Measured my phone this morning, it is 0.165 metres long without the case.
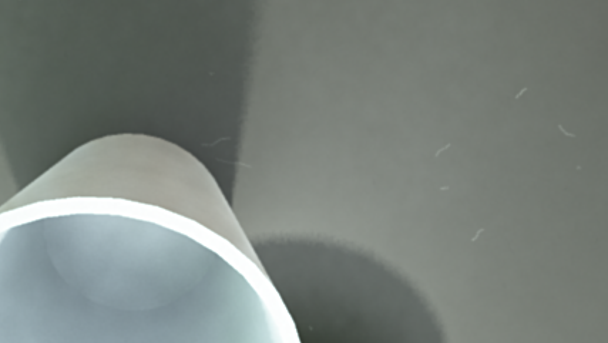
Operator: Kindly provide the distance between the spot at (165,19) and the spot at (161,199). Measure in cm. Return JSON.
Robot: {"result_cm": 9}
